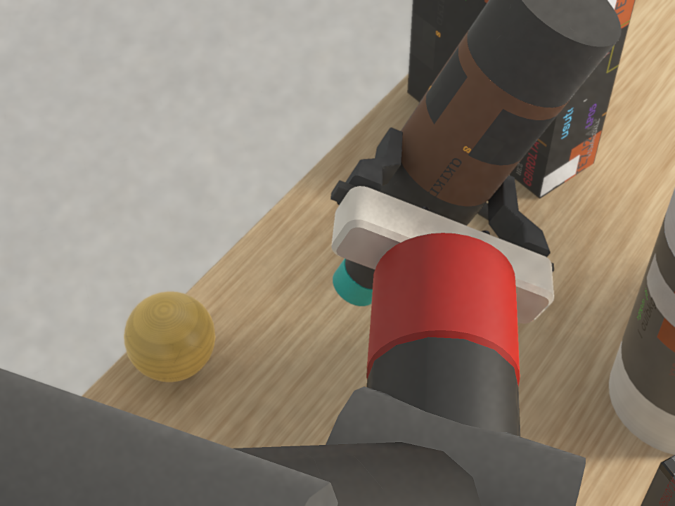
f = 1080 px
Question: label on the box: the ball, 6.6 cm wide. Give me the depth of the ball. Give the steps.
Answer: Real span ≈ 6.6 cm (as stated)
Edges: (129, 316), (209, 356)
Span in pixels = √((209 − 129)² + (356 − 316)²) = 89 px
Depth = focal length × real span ÷ span in pixels = 1080 × 6.6 ÷ 89 = 80.1 cm
